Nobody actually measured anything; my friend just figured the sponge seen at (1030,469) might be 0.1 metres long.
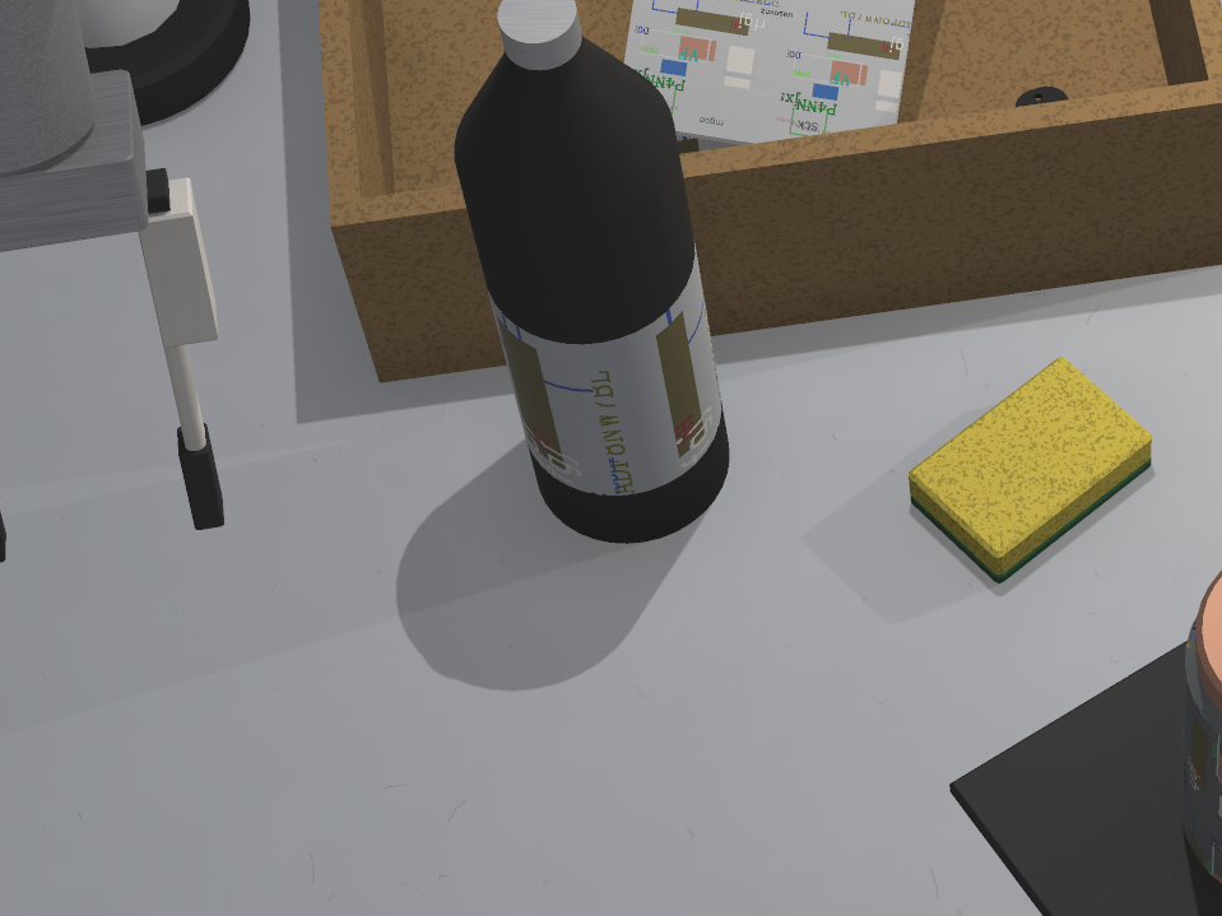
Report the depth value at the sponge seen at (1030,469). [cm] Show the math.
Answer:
Physical size ≈ 9.7 cm
Opposite edges: (945, 535), (1114, 402)
Size in the image = √((1114 - 945)² + (535 - 402)²) = 215 px
Focal length ≈ 3490 px
Depth = focal length · physical size / size in the image = 3490 · 9.7 / 215 = 157.5 cm
